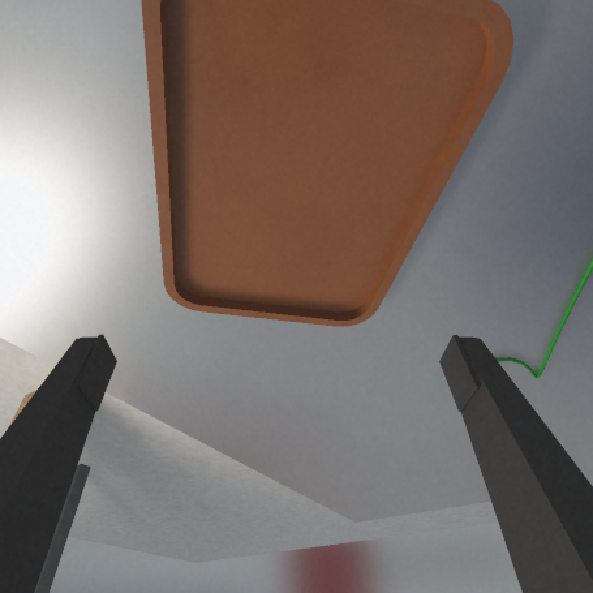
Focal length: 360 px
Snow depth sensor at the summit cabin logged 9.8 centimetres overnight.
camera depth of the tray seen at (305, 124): 17.2 centimetres.
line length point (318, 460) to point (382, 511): 28 centimetres.
